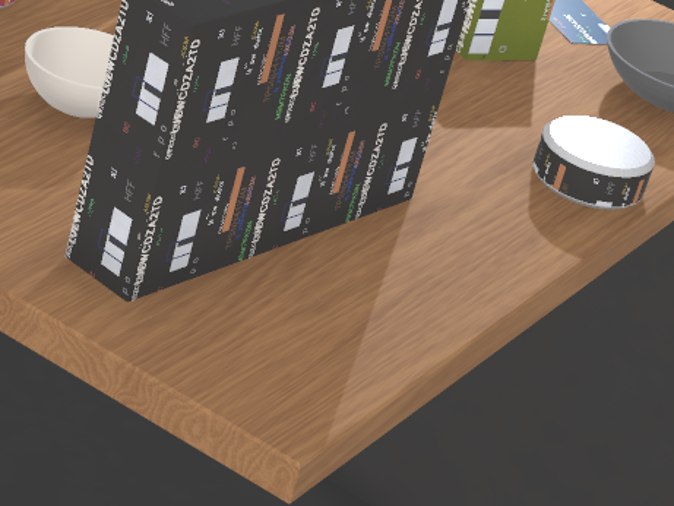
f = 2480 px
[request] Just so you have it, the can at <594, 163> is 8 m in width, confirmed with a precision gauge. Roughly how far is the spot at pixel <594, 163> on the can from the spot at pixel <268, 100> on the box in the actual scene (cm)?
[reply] Straight line: 34 cm.
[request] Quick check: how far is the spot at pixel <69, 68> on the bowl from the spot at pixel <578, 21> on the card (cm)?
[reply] About 52 cm, straight-line.
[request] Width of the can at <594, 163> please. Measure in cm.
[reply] That 8 m doesn't fit this picture. I'd estimate 8 cm.
